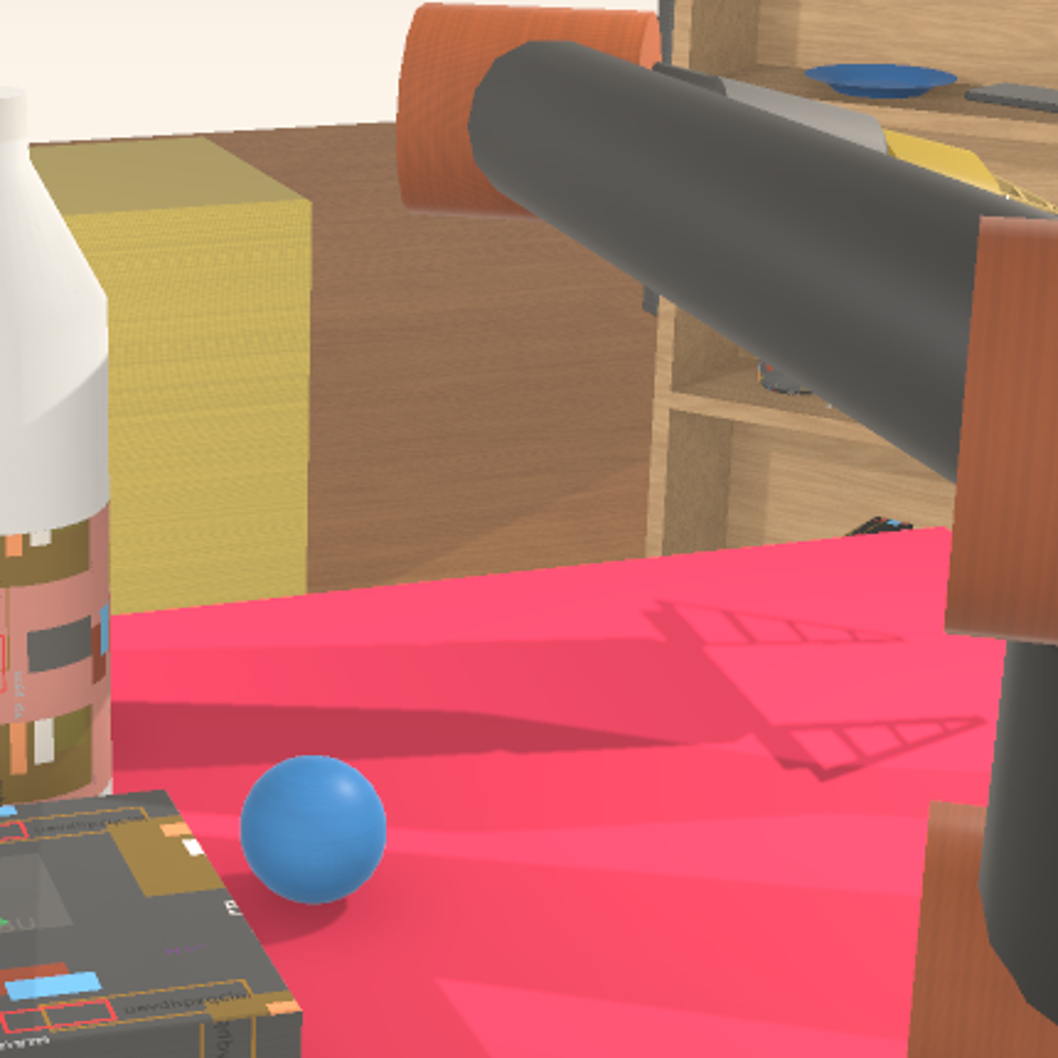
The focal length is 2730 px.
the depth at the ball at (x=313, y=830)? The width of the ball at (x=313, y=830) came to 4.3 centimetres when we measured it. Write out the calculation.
Actual size ≈ 4.3 cm, as given
Edges: (239, 829), (385, 829)
Size in pixels = 385 - 239 = 146 px
Distance = focal length × actual size / size in pixels = 2730 × 4.3 / 146 = 80.4 cm
